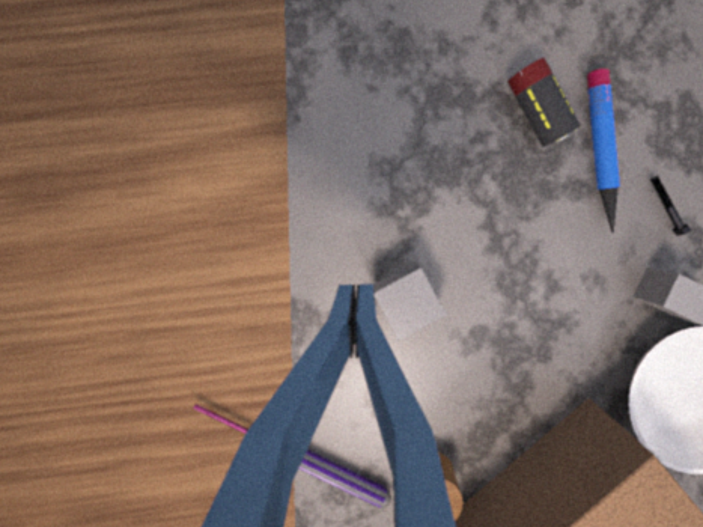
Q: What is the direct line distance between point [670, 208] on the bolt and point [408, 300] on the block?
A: 19.2 centimeters.
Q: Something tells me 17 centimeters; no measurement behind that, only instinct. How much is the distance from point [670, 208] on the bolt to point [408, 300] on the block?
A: 19.2 centimeters.
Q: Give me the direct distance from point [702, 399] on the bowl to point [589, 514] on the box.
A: 13.6 centimeters.
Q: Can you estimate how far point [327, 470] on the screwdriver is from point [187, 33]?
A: 30.5 centimeters.
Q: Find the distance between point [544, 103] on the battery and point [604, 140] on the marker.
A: 5.2 centimeters.
